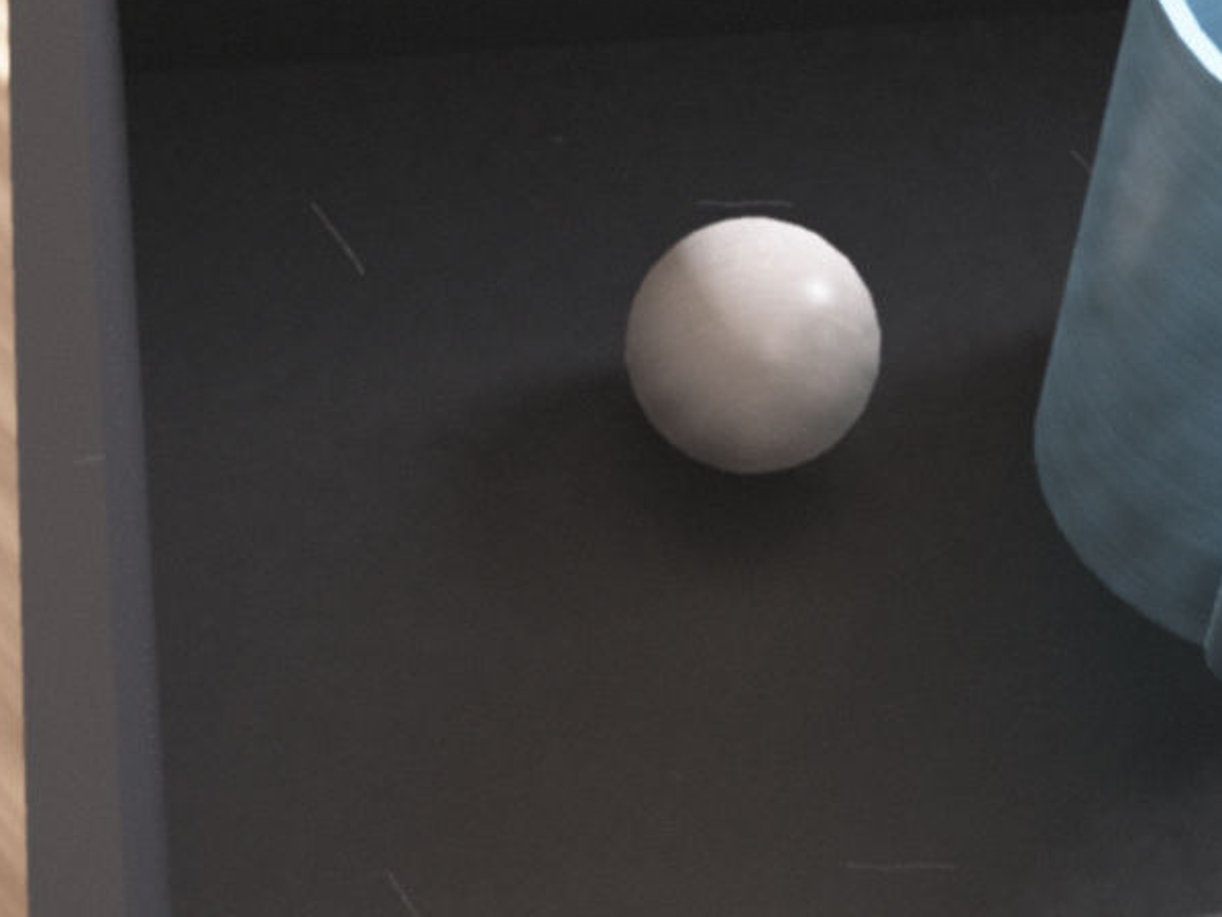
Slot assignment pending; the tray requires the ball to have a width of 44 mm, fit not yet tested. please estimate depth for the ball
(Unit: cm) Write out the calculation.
Real size ≈ 3.9 cm
Edge pixels: (664, 256), (843, 434)
Size in pixels = √((843 − 664)² + (434 − 256)²) = 252 px
Focal length ≈ 3190 px
Depth = focal length × real size / size in pixels = 3190 × 3.9 / 252 = 49.4 cm
